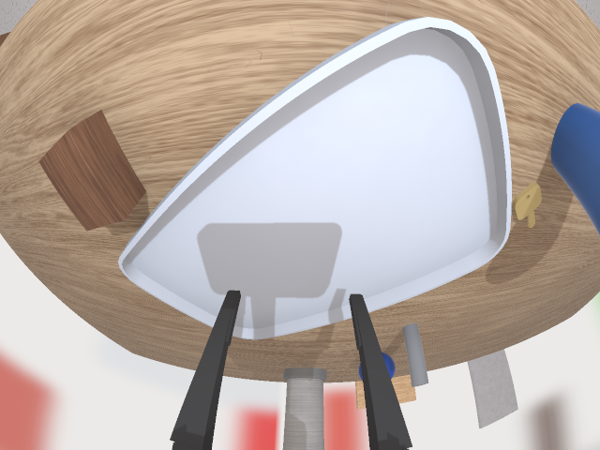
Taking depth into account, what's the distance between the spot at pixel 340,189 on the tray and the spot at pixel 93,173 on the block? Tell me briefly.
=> About 122 millimetres apart.
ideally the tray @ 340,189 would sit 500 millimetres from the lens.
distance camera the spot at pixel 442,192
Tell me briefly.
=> 109 millimetres.
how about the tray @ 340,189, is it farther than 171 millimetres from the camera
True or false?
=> false
